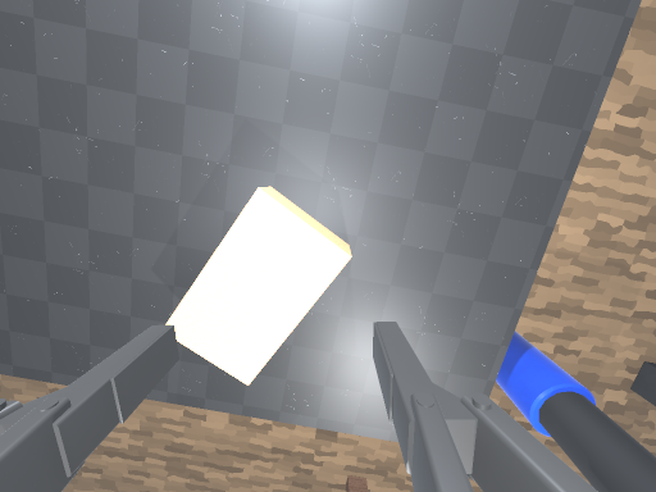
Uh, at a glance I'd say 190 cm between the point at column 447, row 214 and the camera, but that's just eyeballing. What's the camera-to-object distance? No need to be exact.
34 cm.

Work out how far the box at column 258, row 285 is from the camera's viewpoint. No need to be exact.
30 cm.

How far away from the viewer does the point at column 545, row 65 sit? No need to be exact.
30 cm.

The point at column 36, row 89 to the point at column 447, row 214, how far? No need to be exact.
51 cm.

